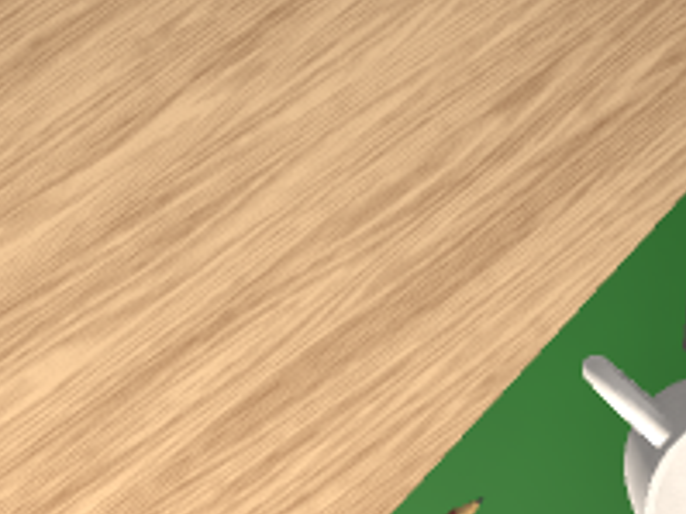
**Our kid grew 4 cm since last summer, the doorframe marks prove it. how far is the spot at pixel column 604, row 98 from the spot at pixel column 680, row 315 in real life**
Approximately 10.3 cm.

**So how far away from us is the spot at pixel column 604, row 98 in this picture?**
Approximately 41.6 cm.

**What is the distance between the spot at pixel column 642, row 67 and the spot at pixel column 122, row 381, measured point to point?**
Approximately 27 cm.

